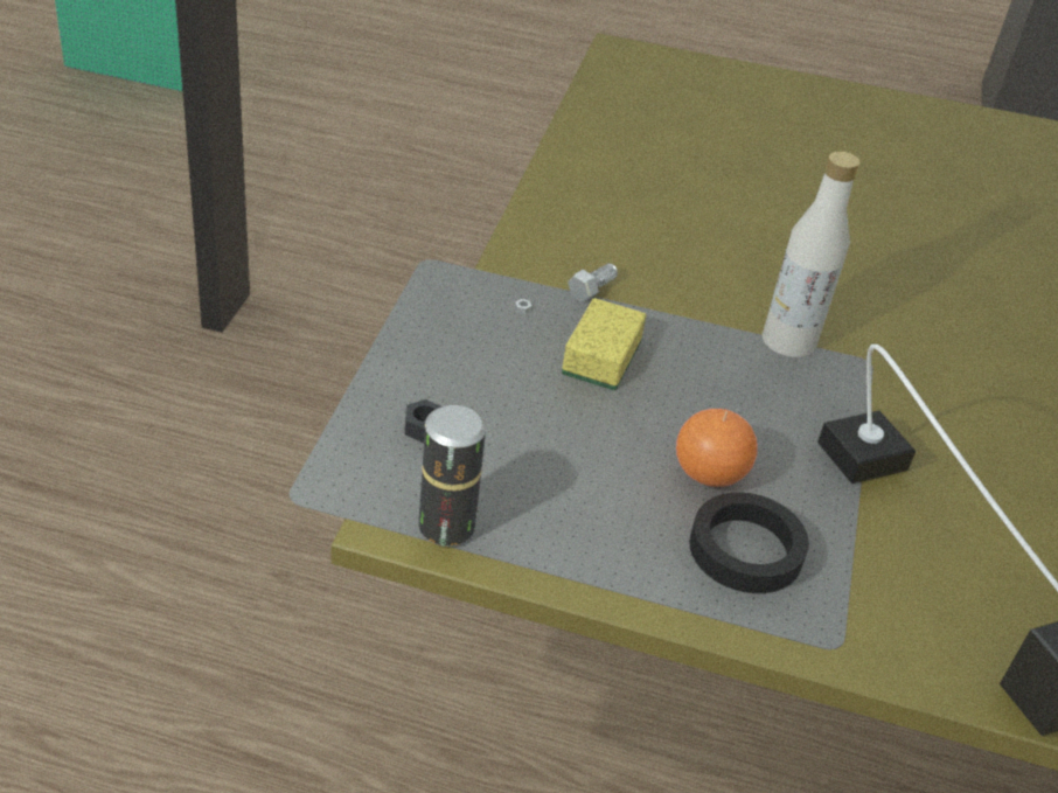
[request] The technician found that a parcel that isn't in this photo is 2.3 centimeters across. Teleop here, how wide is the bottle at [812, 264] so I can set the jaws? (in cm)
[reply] 5.8
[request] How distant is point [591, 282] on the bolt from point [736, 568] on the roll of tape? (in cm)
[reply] 42.9
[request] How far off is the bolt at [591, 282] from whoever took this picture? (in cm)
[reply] 148.7
